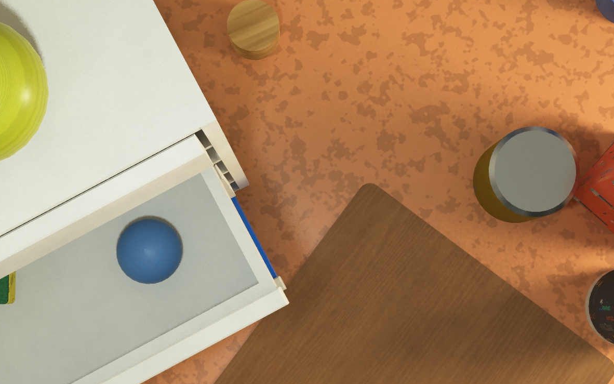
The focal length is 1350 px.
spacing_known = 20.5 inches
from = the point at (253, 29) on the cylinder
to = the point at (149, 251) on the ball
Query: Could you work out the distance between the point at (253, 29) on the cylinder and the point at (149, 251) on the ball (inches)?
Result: 20.5 inches.
